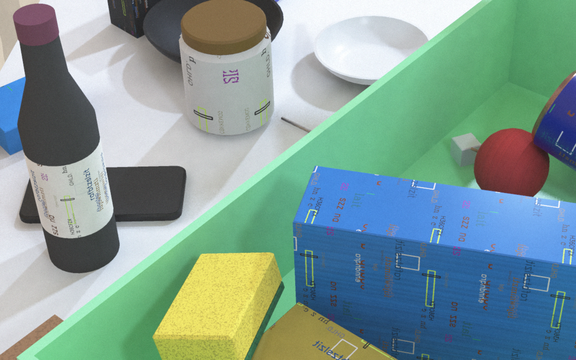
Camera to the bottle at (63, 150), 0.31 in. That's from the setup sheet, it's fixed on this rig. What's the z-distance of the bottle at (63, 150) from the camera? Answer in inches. 0.31 in can't be right. It looks like about 31.7 in.
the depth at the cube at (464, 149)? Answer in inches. around 37.8 in
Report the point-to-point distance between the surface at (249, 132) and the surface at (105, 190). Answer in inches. around 8.2 in
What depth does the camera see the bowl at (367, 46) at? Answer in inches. around 44.4 in
